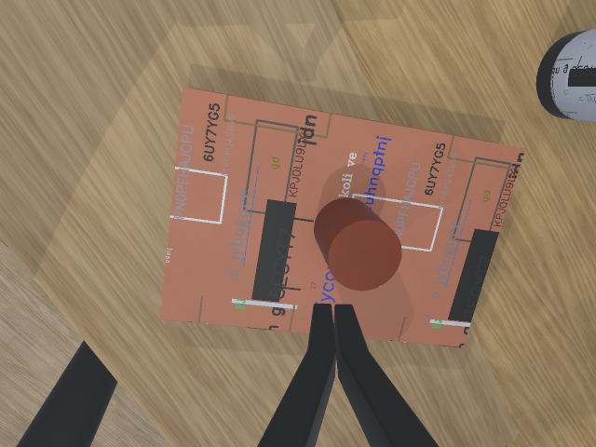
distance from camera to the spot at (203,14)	0.263 m
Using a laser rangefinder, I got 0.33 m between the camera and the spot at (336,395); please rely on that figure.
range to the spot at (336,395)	0.33 m
